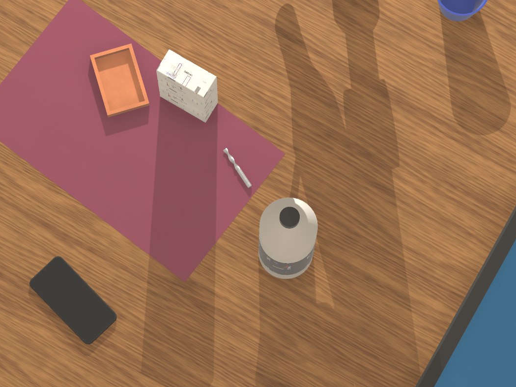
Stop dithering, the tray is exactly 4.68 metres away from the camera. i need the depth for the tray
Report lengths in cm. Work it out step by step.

Depth = 468.0 cm, as given
No estimate is needed, so the answer is 468.0 cm.
